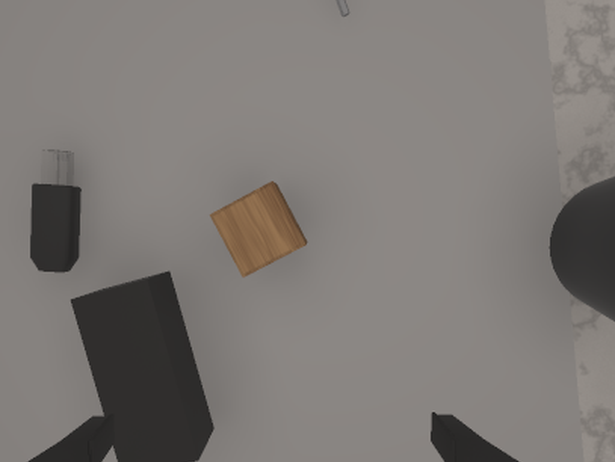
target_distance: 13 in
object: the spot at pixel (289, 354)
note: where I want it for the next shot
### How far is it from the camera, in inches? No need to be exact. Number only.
9

